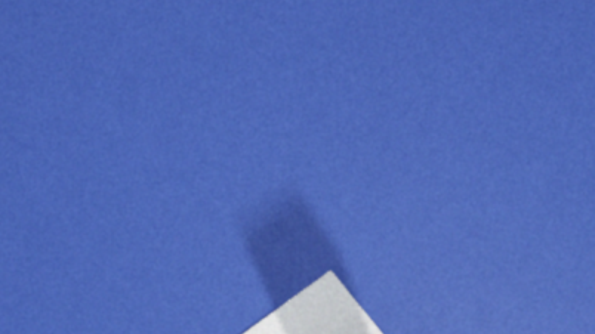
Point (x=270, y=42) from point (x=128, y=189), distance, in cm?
About 9.4 centimetres.
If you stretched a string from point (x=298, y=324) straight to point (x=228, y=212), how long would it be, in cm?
About 6.4 centimetres.
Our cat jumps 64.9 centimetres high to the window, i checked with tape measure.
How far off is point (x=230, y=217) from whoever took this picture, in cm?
About 25.5 centimetres.
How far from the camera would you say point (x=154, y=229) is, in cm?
About 25.6 centimetres.
